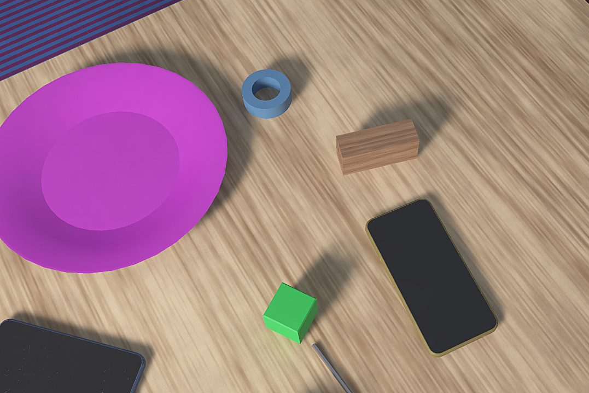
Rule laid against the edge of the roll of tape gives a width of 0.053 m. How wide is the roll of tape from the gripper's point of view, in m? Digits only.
0.053
